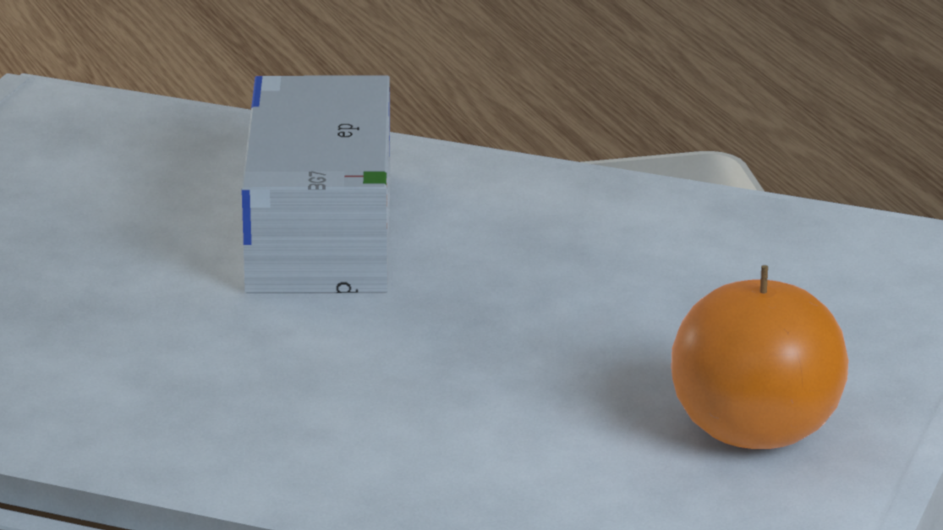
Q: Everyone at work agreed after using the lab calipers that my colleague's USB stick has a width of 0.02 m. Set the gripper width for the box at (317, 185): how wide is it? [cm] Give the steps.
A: Depth ≈ 122.0 cm
Endpoints: (242, 184), (389, 184)
Size in the image = 389 − 242 = 147 px
Focal length ≈ 3160 px
Real size = depth × size in the image / focal length = 122.0 × 147 / 3160 = 5.7 cm
